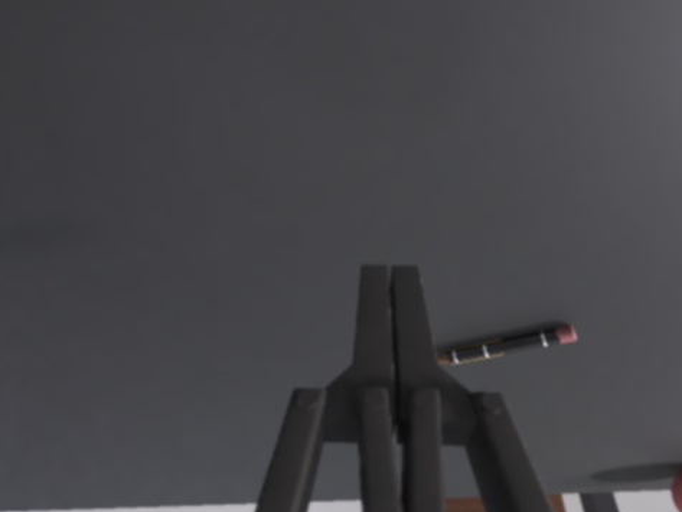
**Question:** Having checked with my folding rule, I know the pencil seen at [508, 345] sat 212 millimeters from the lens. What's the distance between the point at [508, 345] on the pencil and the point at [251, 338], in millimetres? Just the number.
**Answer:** 129

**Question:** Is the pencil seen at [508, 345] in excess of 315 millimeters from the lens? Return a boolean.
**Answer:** false

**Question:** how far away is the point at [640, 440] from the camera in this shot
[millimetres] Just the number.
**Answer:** 300

